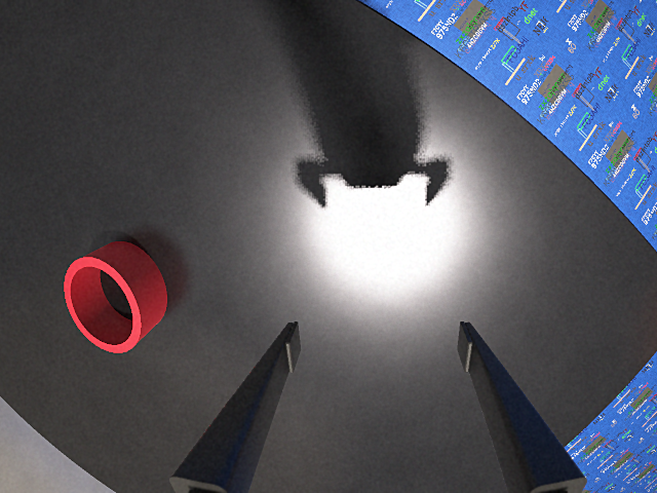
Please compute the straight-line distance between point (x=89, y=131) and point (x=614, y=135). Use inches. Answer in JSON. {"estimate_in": 55}
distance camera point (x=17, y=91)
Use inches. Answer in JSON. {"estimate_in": 11.8}
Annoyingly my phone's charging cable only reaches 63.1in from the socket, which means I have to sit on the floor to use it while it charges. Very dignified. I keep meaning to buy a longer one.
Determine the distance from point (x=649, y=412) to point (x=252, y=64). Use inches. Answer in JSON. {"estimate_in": 84.9}
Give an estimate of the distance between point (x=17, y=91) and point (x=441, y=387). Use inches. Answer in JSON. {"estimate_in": 21.4}
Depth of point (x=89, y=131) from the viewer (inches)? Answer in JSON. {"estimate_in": 11.9}
